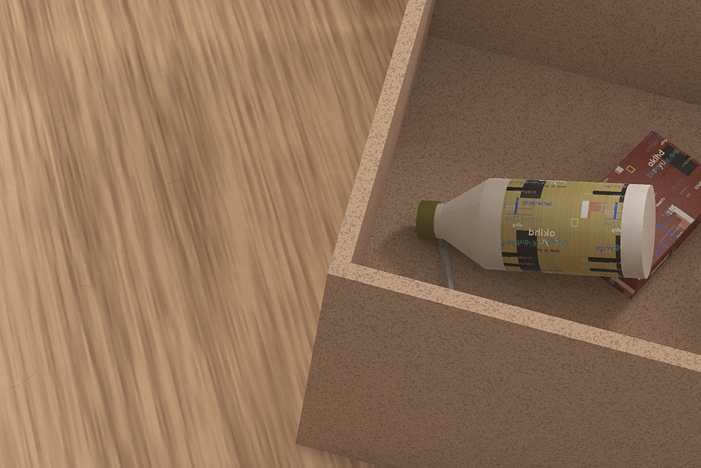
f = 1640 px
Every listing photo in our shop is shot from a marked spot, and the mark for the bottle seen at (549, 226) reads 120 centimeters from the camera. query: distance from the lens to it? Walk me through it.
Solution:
Depth = 120.0 cm (from the question)
So the depth is 120.0 cm.
